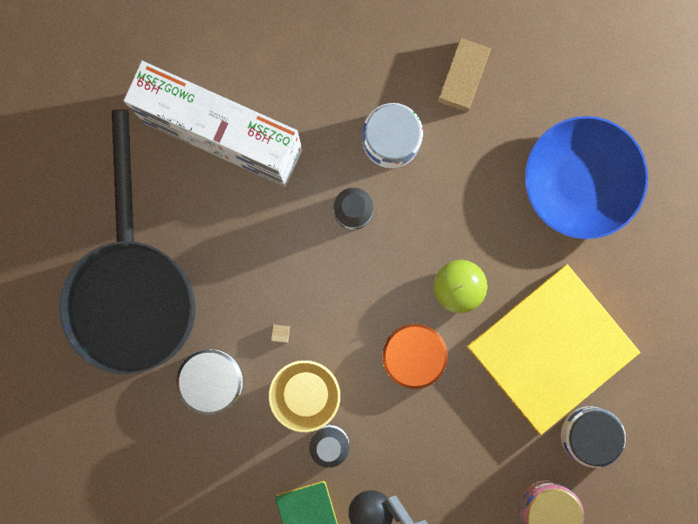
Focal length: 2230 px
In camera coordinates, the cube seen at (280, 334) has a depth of 2.91 m.
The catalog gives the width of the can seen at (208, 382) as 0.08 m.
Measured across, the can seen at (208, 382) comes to 0.08 m.
